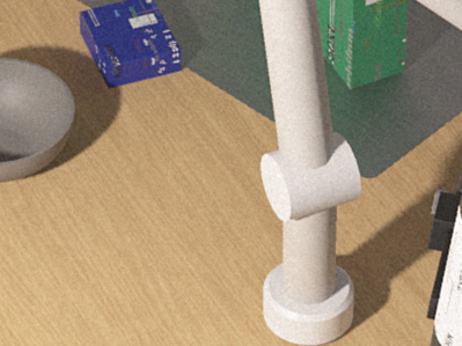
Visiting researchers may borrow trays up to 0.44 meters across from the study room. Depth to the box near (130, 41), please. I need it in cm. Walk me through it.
True size: about 7.6 cm
Edge pixels: (89, 51), (170, 31)
Apparent size = sqrt((170 - 89)^2 + (51 - 31)^2) = 83 px
Focal length: about 2960 px
Depth = focal length * true size / apparent size = 2960 * 7.6 / 83 = 271.0 cm
